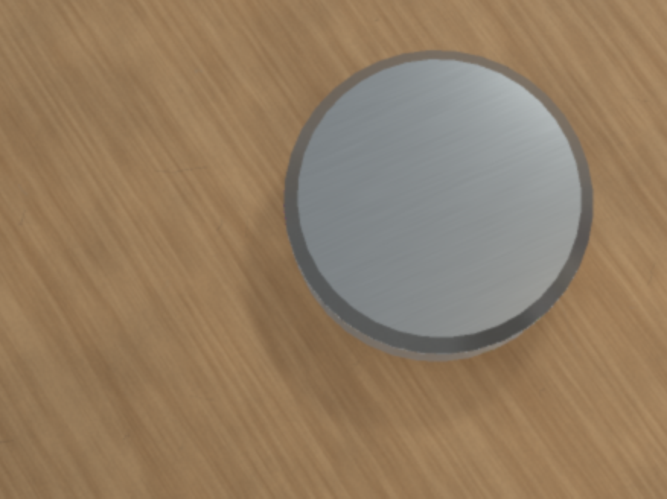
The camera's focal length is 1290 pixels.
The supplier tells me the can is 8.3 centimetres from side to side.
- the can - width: 8.3 centimetres
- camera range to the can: 34.8 centimetres
